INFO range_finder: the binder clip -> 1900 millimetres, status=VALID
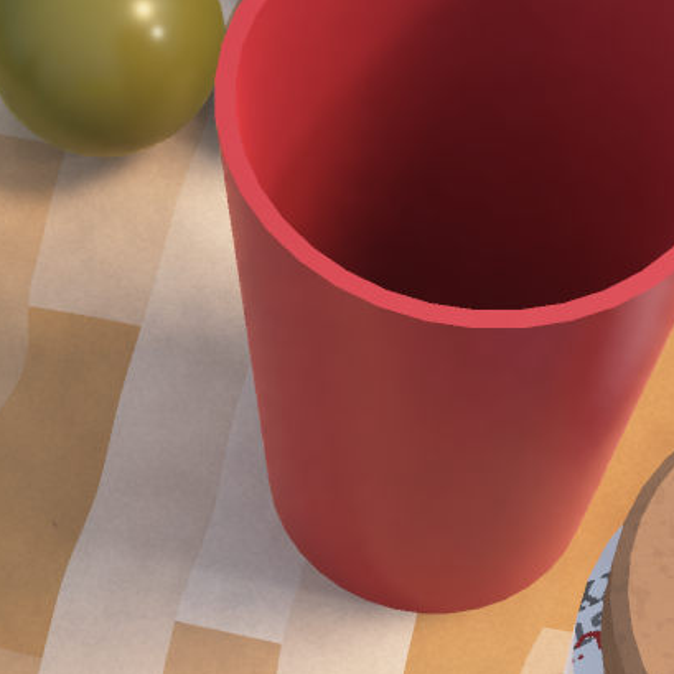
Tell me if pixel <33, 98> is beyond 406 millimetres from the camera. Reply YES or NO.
YES.

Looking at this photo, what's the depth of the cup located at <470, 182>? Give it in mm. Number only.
586

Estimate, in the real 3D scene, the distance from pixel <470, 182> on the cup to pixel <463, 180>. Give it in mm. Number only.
1

